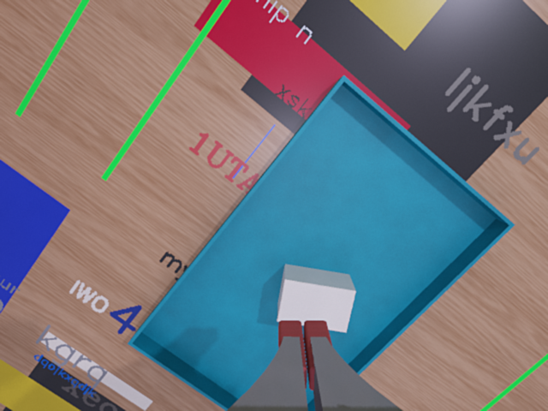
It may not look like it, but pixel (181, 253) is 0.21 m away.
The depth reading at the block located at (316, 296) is 0.19 m.
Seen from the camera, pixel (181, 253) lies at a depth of 0.21 m.
